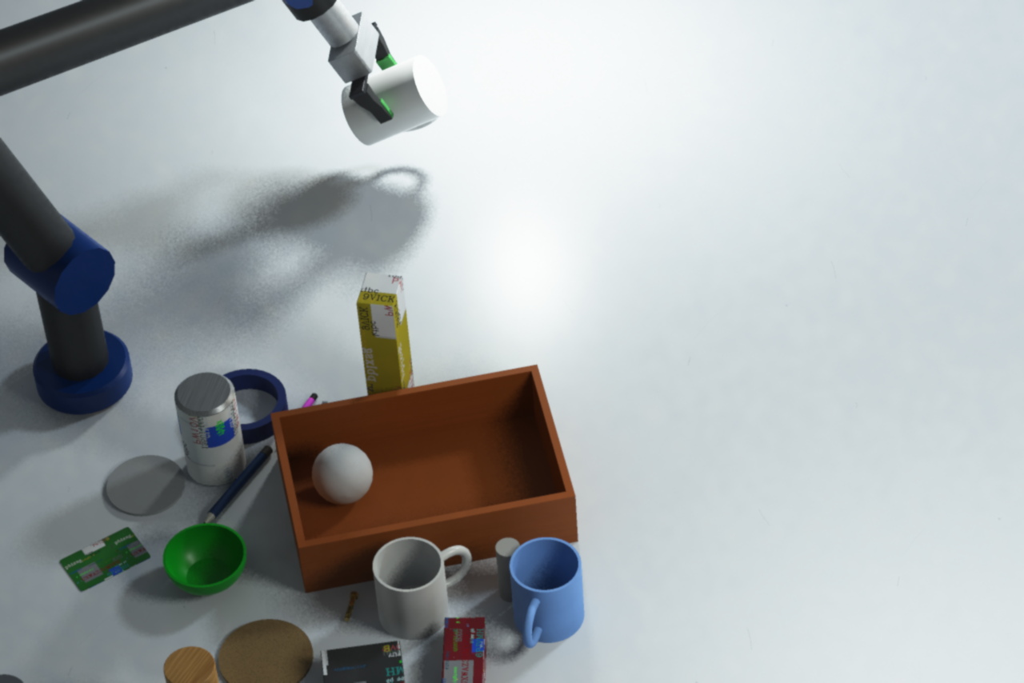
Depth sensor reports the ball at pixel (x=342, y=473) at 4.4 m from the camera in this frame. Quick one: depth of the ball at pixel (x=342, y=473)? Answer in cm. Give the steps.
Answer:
Distance ≈ 440.0 cm (as stated)
There's nothing to calculate: the depth is 440.0 cm.
